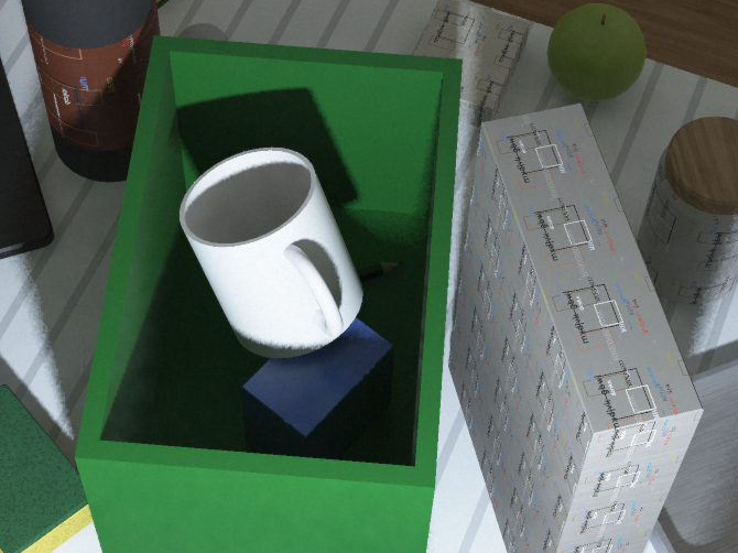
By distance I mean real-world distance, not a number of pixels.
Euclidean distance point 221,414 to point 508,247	30 centimetres
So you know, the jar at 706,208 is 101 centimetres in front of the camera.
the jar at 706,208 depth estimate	101 centimetres
